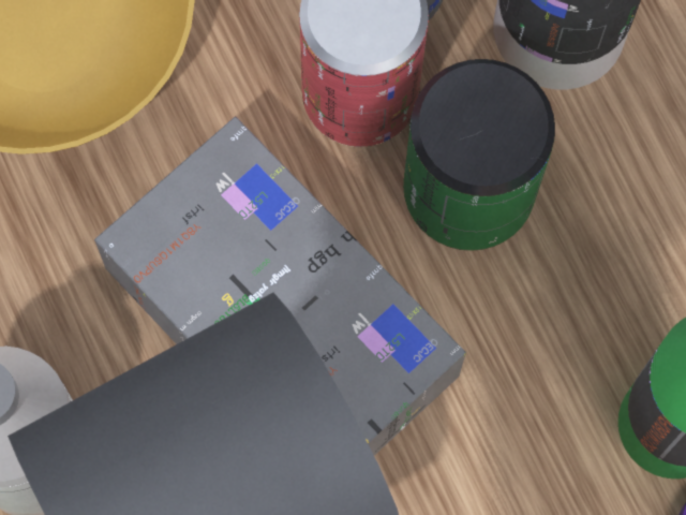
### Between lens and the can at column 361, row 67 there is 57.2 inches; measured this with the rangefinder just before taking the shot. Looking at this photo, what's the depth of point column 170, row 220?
The depth of point column 170, row 220 is 59.4 inches.

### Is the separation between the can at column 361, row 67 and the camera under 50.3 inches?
no

